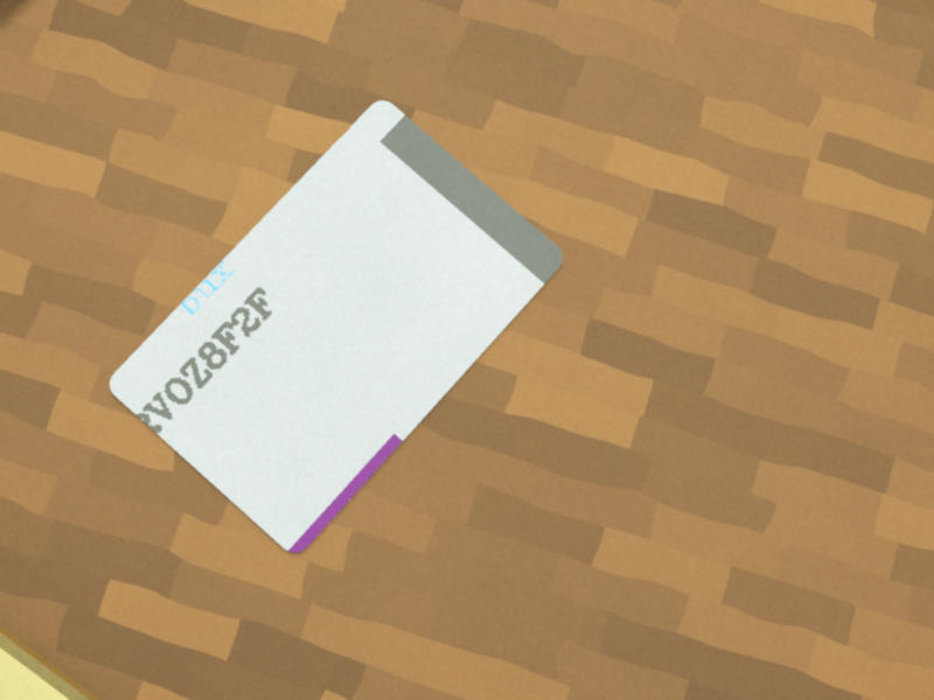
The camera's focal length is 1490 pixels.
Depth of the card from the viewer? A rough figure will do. It's roughly 31 cm from the lens.
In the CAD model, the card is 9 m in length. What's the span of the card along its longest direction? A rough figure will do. 9 m can't be right. It looks like about 9 cm.
